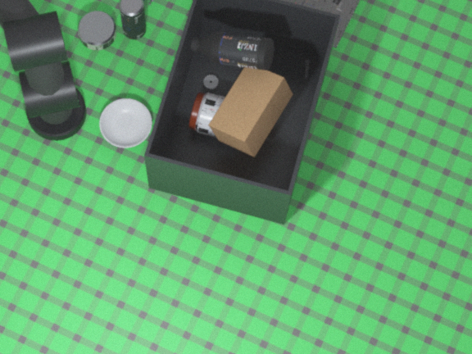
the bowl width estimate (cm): 11
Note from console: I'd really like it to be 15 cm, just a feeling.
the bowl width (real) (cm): 11
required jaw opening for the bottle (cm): 6
